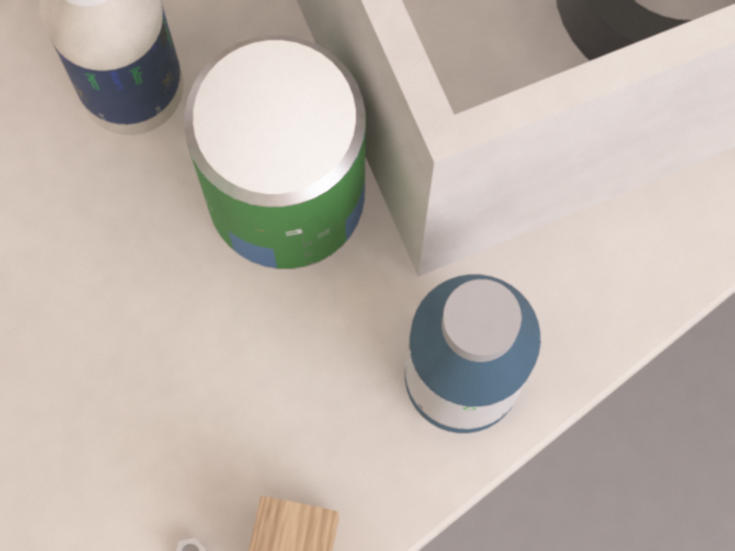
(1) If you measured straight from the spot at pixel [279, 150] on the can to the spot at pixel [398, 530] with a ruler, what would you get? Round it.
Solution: approx. 7in
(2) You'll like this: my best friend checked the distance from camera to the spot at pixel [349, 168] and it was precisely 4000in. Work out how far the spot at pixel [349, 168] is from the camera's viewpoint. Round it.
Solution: It looks closer to 26in, so I'd double-check that 4000in.
